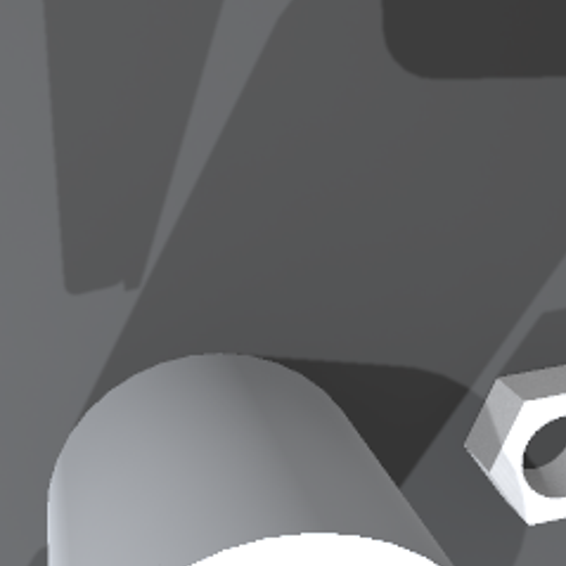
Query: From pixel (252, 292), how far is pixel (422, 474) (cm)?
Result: 3.9 cm.
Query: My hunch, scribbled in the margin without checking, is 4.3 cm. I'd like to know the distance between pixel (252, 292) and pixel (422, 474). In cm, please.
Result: 3.9 cm.
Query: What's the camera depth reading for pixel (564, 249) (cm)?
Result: 15.7 cm.
